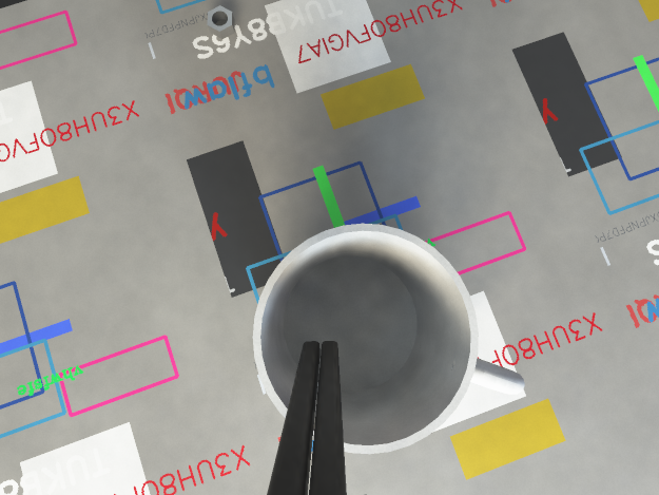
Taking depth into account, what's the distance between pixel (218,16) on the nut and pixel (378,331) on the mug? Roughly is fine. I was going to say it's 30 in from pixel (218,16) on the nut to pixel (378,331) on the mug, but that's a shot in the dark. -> Approx. 9 in
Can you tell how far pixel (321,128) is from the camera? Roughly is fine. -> Approx. 11 in
